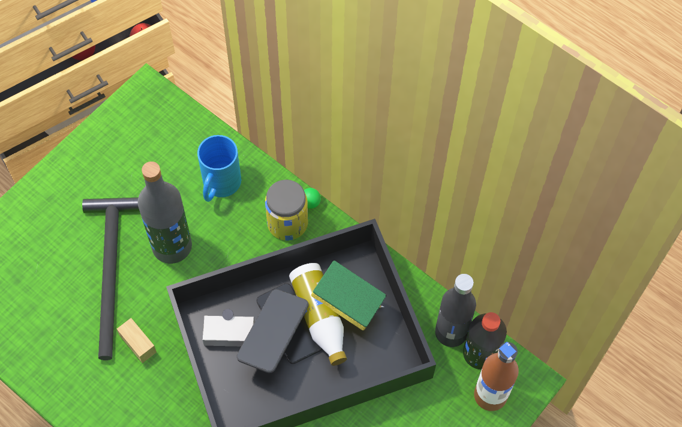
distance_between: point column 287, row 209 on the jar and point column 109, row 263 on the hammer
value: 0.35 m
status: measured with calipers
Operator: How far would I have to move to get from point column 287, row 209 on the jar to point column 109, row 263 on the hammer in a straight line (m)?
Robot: 0.35 m
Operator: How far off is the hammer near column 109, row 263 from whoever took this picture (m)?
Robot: 2.23 m
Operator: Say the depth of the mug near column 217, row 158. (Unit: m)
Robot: 2.33 m
